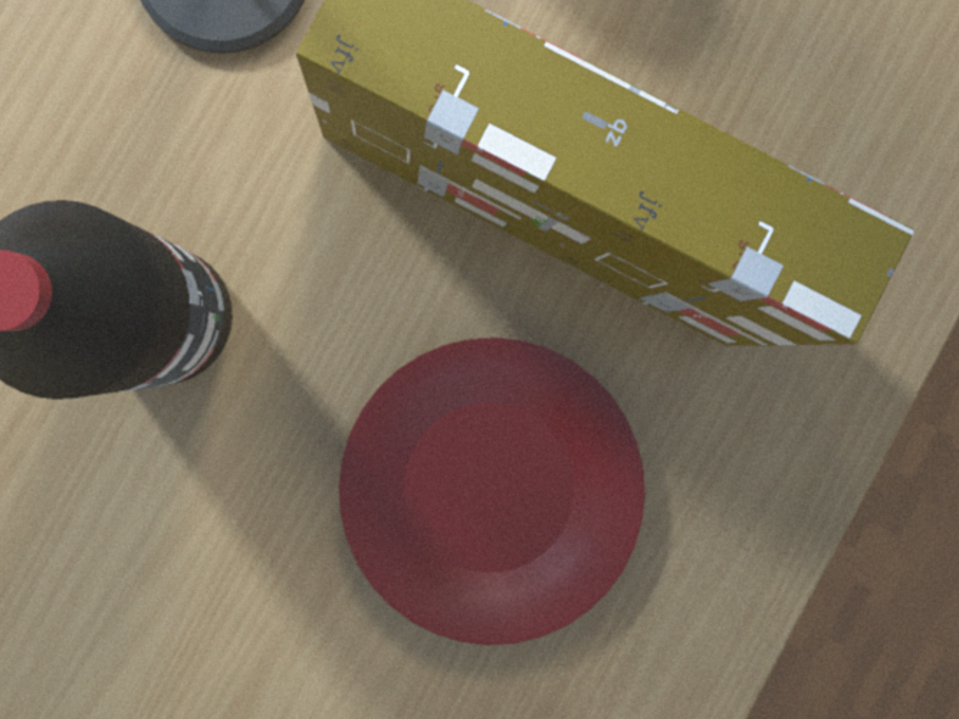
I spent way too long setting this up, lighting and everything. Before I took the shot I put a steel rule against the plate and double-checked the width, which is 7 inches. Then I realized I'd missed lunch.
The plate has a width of 7 inches.
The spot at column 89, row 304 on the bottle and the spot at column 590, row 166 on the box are 9 inches apart.
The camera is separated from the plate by 27 inches.
